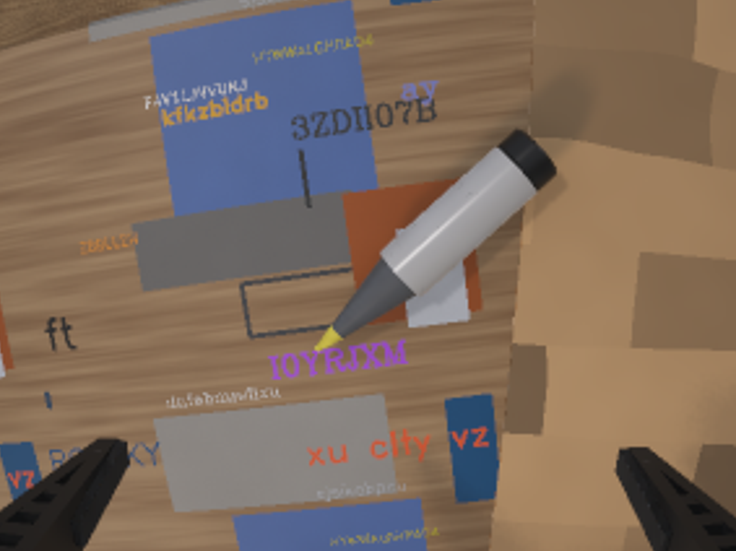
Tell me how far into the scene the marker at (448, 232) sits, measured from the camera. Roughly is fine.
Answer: 0.22 m
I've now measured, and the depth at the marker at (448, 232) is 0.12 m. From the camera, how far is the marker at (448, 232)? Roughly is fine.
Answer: 0.12 m
